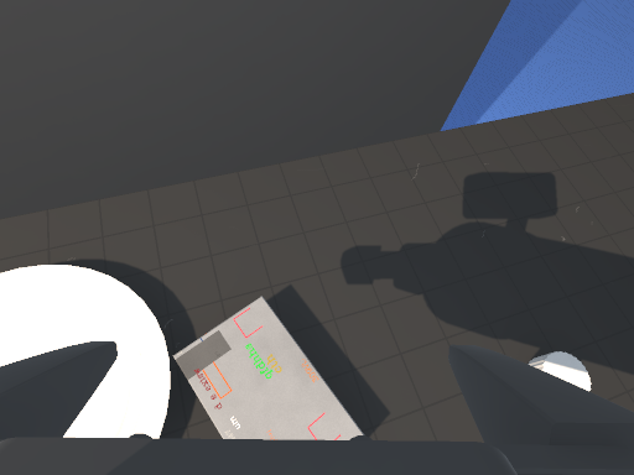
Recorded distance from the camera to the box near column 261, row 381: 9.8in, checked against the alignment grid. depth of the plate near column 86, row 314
That's 11.2in.
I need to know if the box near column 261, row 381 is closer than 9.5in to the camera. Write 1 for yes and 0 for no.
0
